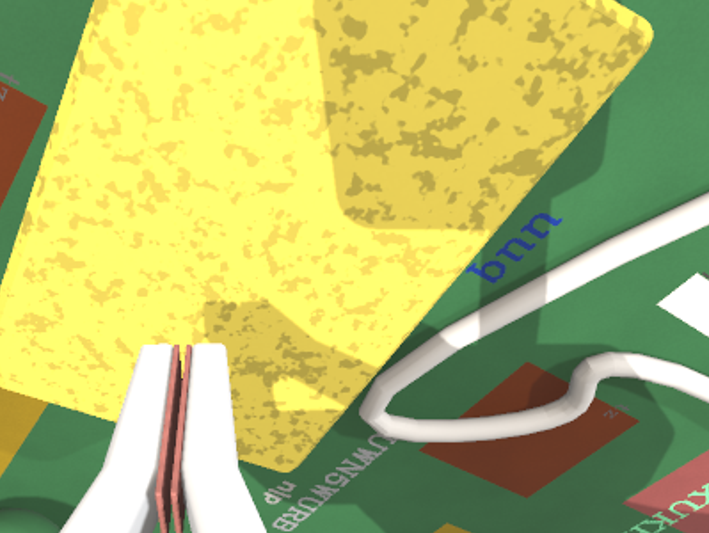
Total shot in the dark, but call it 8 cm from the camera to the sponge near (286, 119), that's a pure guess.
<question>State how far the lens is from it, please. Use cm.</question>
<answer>9.6 cm</answer>
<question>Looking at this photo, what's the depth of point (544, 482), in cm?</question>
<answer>22.5 cm</answer>
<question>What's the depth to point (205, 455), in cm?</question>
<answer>7.7 cm</answer>
